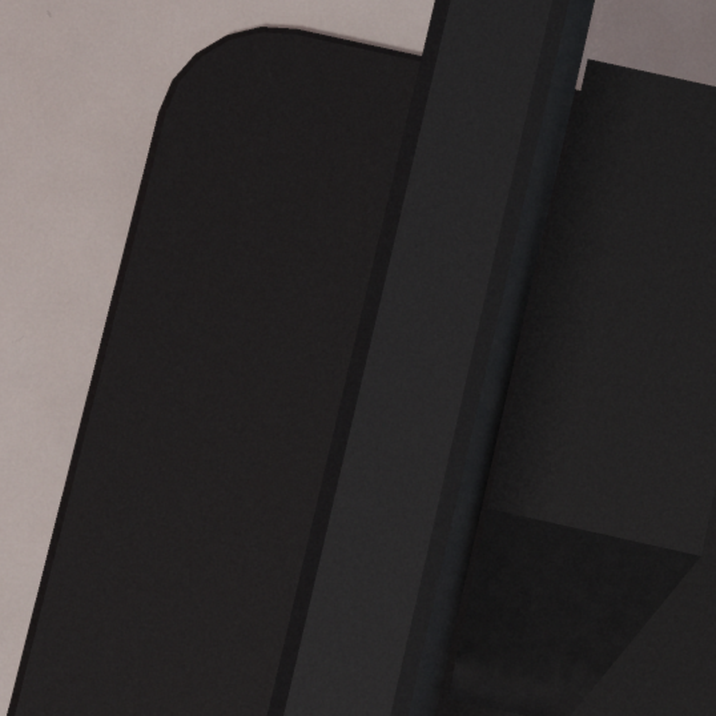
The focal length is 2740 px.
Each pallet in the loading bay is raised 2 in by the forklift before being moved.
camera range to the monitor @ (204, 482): 23 in
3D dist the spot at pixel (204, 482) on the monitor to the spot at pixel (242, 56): 4 in
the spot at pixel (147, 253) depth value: 24 in
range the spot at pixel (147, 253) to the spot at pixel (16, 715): 4 in
